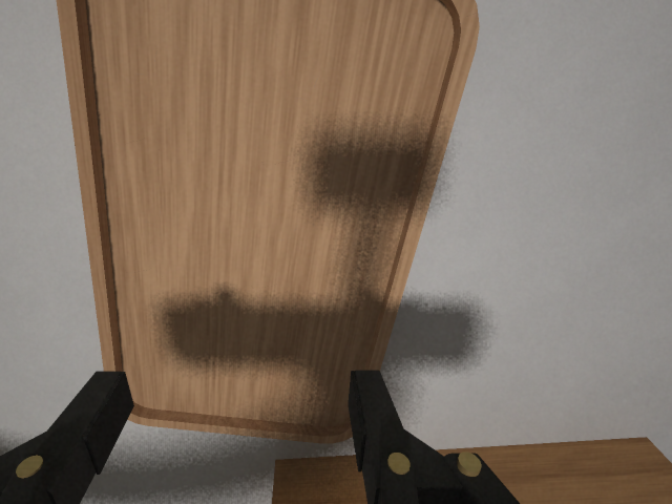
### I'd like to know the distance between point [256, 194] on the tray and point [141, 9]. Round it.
8 centimeters

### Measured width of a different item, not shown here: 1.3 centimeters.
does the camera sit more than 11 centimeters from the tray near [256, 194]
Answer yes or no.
Yes

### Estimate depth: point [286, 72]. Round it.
15 centimeters

